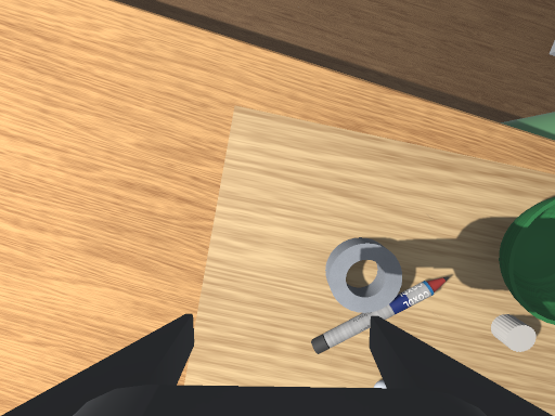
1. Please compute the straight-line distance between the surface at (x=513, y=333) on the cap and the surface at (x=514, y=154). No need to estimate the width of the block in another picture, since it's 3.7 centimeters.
about 14.8 centimeters
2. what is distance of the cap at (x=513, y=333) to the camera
about 23.3 centimeters
